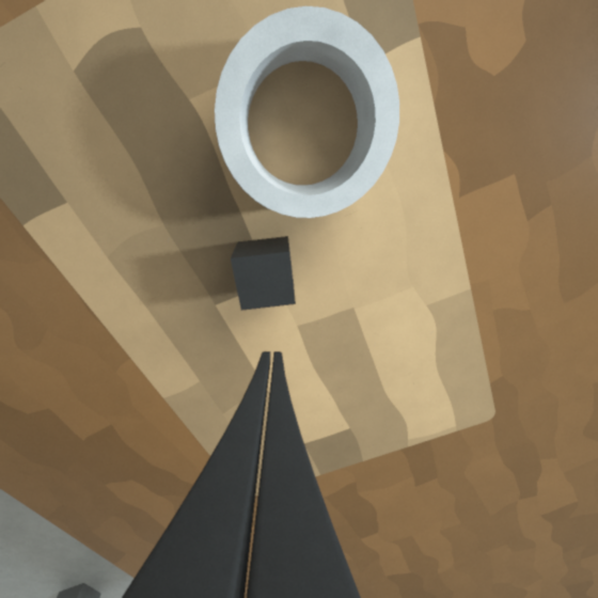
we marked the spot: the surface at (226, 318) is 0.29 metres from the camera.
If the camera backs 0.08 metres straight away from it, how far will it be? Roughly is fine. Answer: 0.37 metres
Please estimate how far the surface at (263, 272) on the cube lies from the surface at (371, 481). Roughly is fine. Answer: about 0.31 metres
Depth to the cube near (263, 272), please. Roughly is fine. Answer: about 0.23 metres
